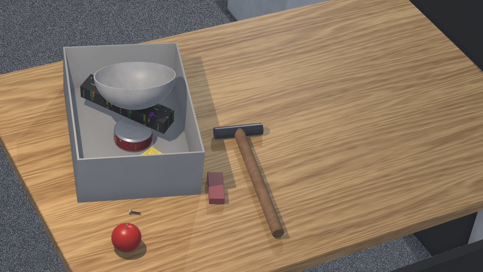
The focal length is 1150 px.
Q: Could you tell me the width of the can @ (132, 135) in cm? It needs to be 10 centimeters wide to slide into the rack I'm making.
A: 9 centimeters or so.
